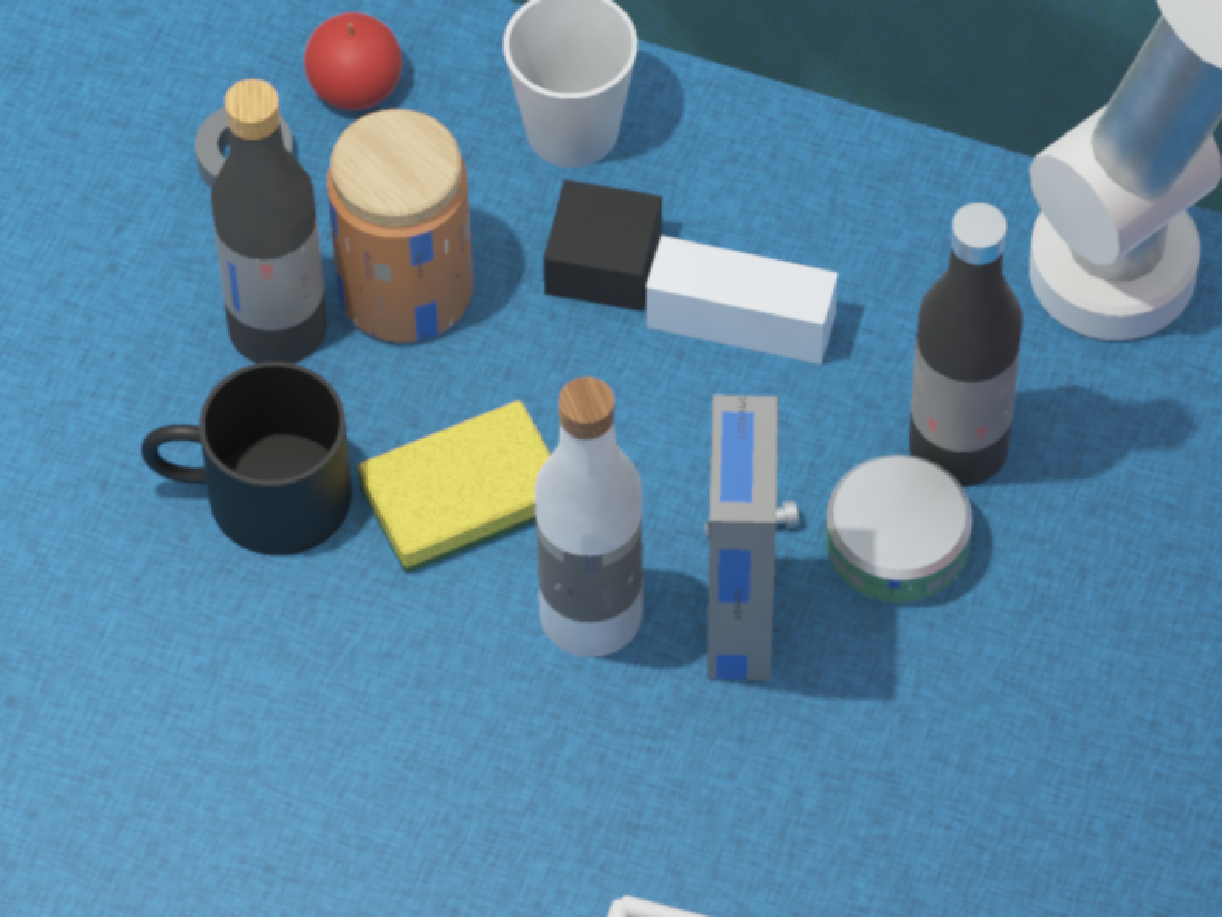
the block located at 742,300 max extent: 11 centimetres
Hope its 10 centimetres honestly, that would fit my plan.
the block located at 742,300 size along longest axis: 11 centimetres
